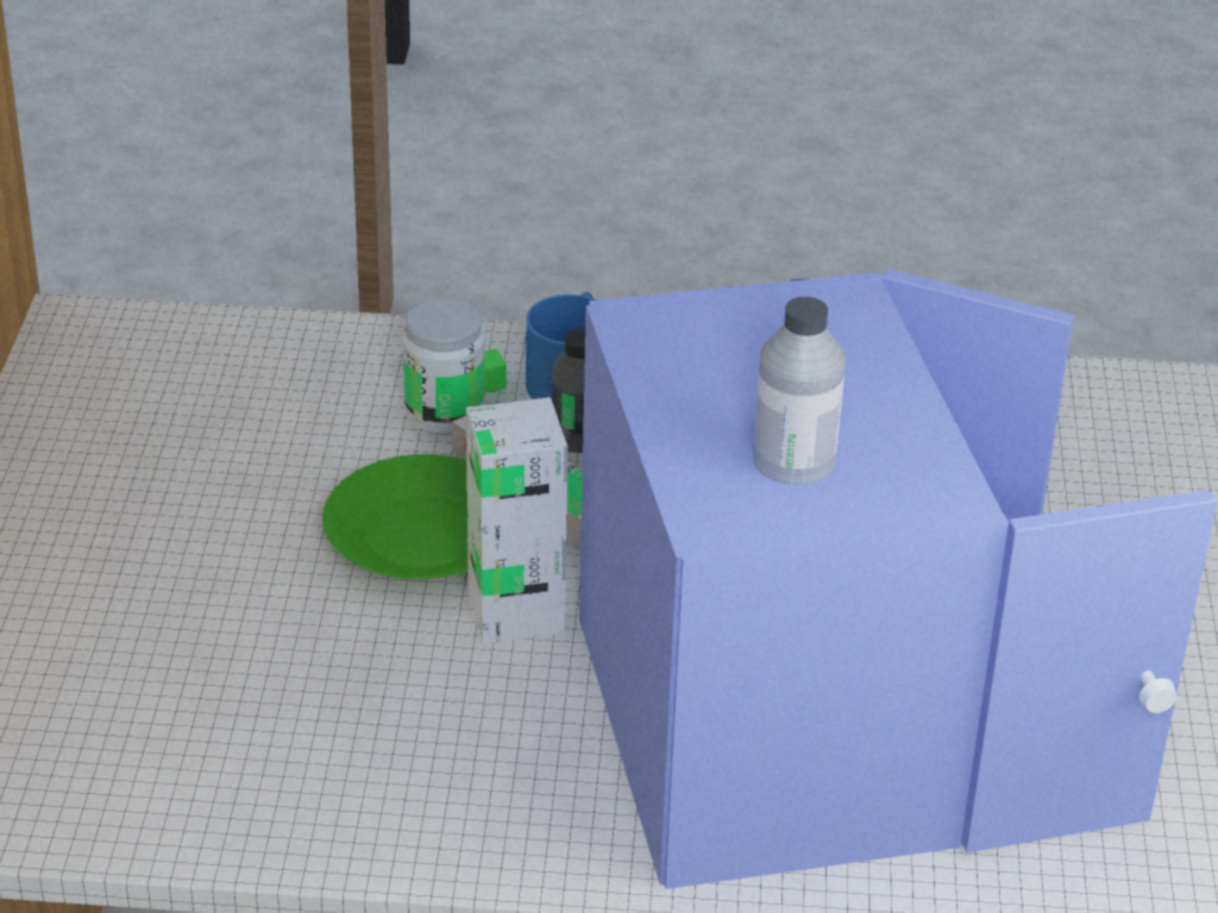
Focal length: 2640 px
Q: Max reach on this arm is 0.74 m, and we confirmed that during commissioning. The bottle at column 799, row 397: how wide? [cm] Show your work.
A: Depth ≈ 186.3 cm
Edges: (758, 387), (841, 394)
Size in the image = √((841 − 758)² + (394 − 387)²) = 83 px
True size = depth × size in the image / focal length = 186.3 × 83 / 2640 = 5.9 cm
